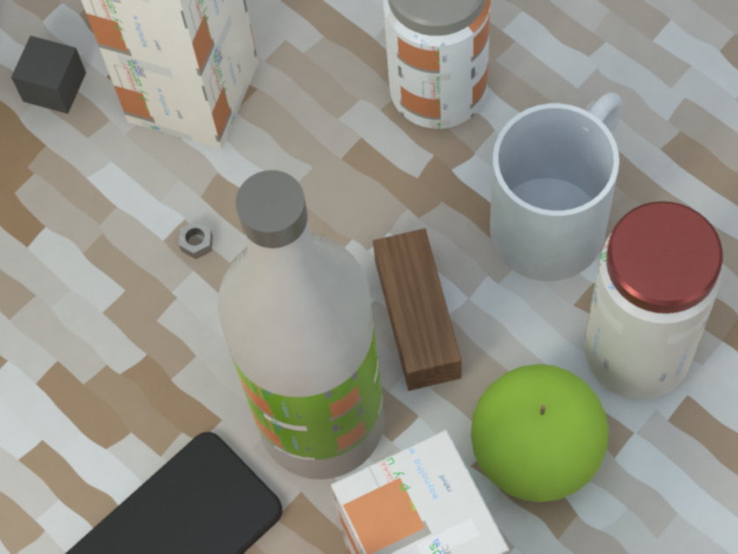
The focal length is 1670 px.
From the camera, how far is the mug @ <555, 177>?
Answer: 1.053m
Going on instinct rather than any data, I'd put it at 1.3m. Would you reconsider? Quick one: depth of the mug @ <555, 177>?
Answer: 1.053m
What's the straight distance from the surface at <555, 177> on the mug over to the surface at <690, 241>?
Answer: 0.19m
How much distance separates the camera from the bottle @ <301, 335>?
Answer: 0.8m
